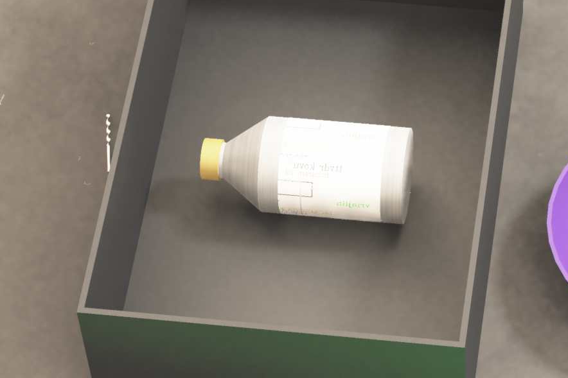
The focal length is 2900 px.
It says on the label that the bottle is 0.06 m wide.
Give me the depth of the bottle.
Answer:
1.8 m
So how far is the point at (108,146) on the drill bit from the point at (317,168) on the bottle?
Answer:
0.16 m
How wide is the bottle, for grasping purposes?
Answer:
0.06 m
